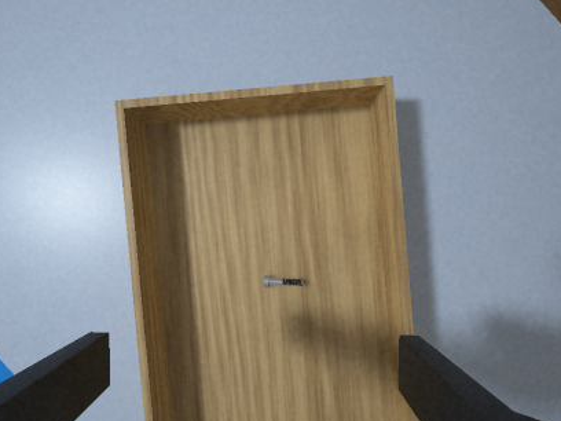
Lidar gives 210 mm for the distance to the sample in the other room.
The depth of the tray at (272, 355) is 227 mm.
